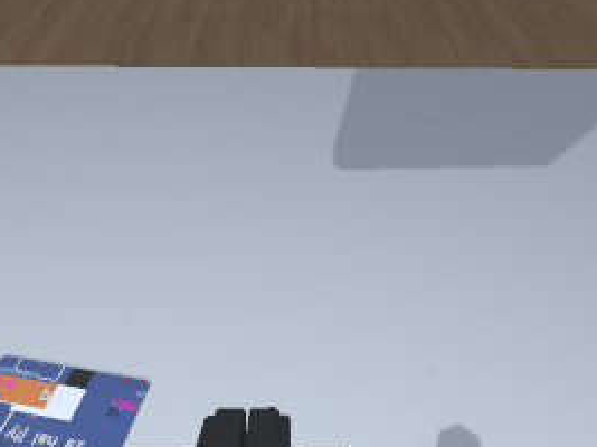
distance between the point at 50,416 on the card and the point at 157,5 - 246.7 cm.
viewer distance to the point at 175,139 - 48.6 cm.
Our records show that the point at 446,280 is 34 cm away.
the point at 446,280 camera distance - 34 cm.
